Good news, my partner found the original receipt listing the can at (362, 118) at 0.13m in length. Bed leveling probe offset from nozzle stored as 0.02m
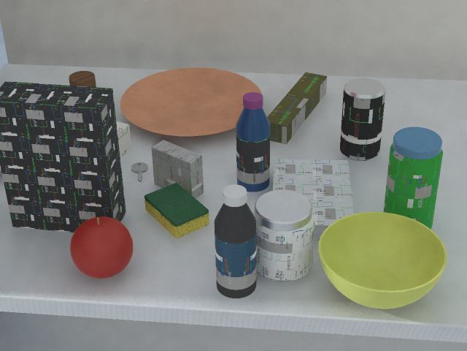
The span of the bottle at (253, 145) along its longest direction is 0.15m.
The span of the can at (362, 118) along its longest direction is 0.13m.
